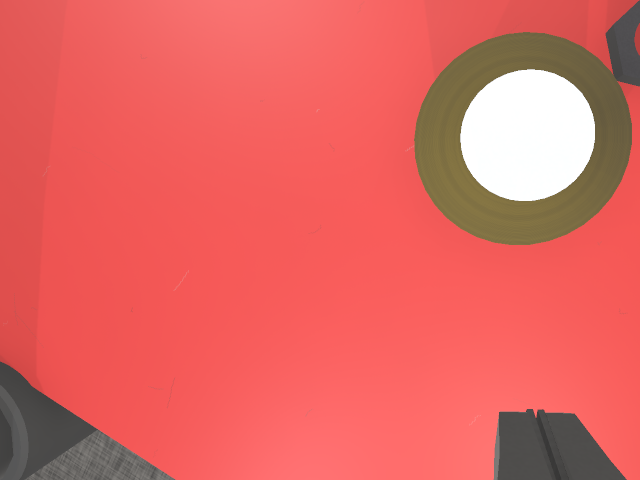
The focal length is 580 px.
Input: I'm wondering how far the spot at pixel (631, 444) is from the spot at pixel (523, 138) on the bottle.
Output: ~23.1 centimeters
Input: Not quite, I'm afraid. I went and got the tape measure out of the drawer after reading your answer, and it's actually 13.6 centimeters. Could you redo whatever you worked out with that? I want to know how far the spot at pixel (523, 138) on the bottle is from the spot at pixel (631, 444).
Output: 13.6 centimeters
